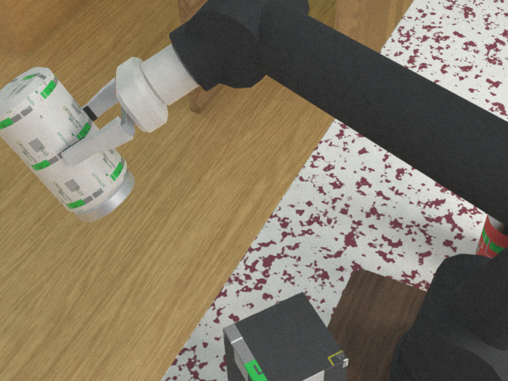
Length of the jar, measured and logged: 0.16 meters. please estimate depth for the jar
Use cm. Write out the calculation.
Actual span: about 16.0 cm (given)
Edges: (8, 83), (113, 210)
Span in pixels = sqrt((113 - 8)^2 + (210 - 83)^2) = 165 px
Focal length: about 780 px
Distance from the camera = focal length * actual span / span in pixels = 780 * 16.0 / 165 = 75.6 cm
